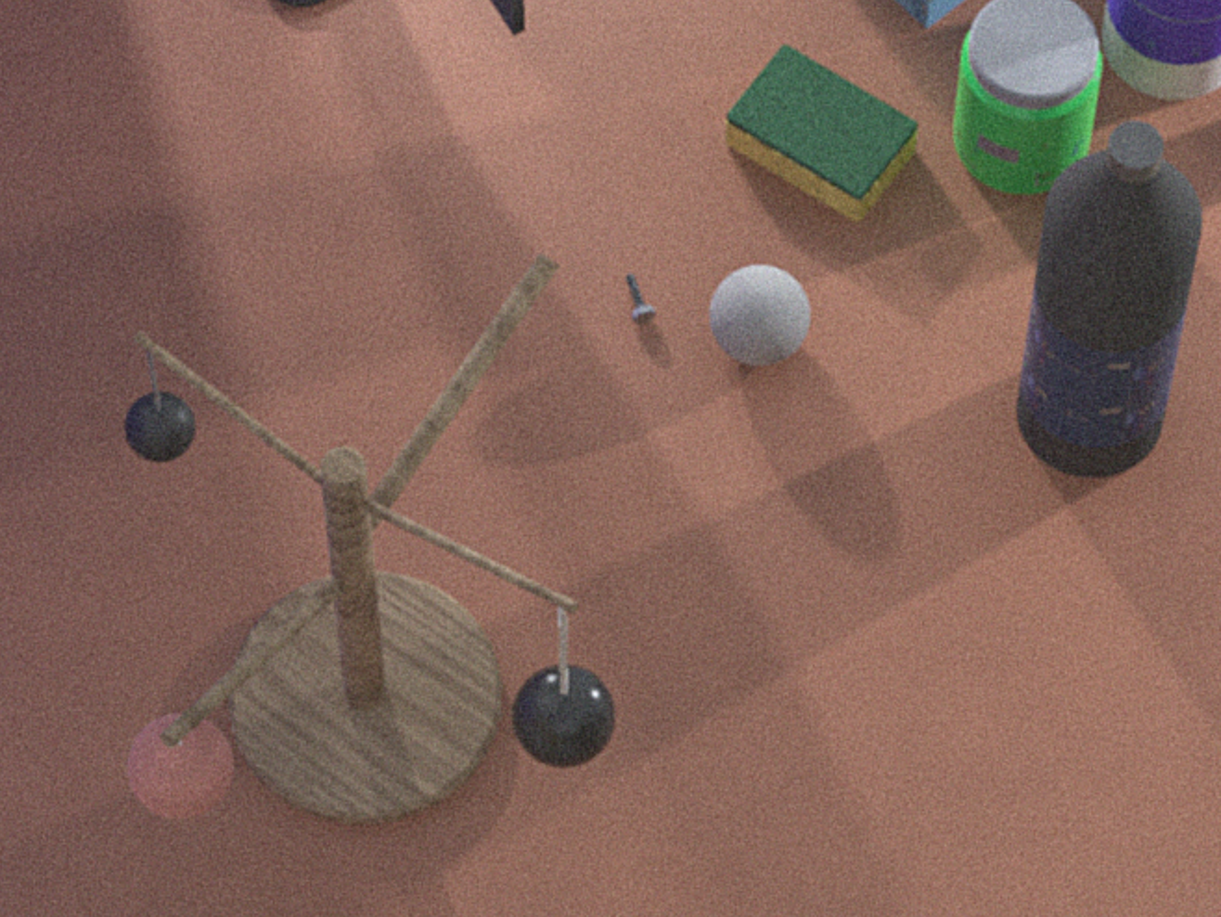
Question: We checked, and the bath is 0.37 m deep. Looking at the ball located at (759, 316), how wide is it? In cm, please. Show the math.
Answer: Distance from the camera ≈ 309.7 cm
Edge pixels: (711, 315), (809, 315)
Apparent size = 809 − 711 = 98 px
Focal length ≈ 5250 px
Actual size = distance from the camera × apparent size / focal length = 309.7 × 98 / 5250 = 5.8 cm
